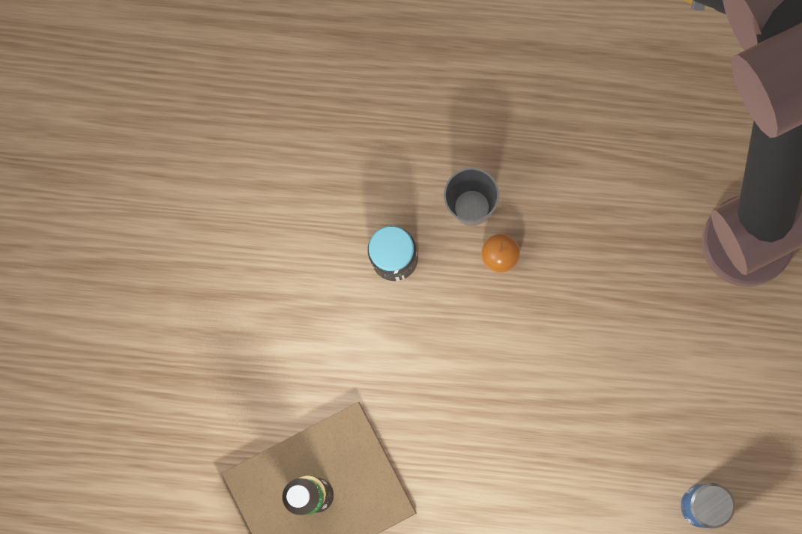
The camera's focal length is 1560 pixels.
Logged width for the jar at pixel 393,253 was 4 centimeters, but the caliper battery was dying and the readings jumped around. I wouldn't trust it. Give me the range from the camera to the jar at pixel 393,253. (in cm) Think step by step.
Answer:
Real span ≈ 7.1 cm
Endpoints: (371, 264), (414, 242)
Apparent span = √((414 - 371)² + (264 - 242)²) = 48 px
Depth = focal length · real span / apparent span = 1560 · 7.1 / 48 = 230.8 cm
